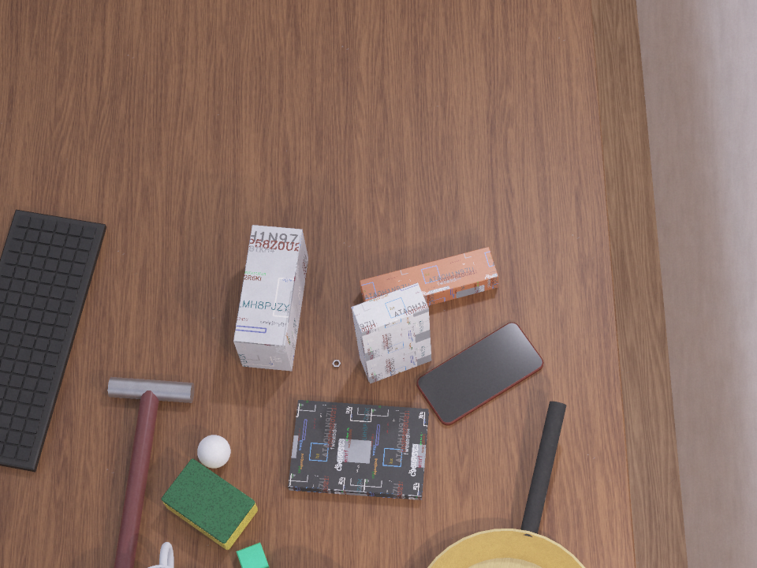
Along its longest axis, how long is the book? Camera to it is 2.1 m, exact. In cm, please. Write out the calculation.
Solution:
Depth: about 210.0 cm (given)
Opposite edges: (292, 444), (425, 454)
Apparent span = sqrt((425 - 292)^2 + (454 - 444)^2) = 133 px
Focal length: about 1650 px
Physical span = depth * apparent span / focal length = 210.0 * 133 / 1650 = 16.9 cm
